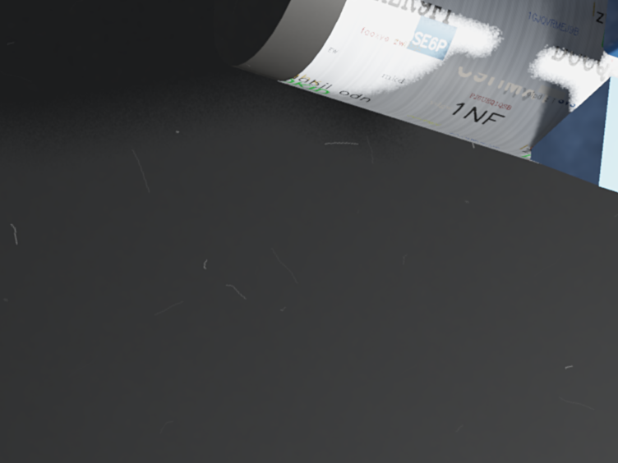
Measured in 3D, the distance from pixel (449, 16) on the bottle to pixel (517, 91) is 3 centimetres.
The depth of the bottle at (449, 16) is 72 centimetres.
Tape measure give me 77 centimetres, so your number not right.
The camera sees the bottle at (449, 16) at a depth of 77 centimetres.
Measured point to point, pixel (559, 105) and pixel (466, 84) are 3 centimetres apart.
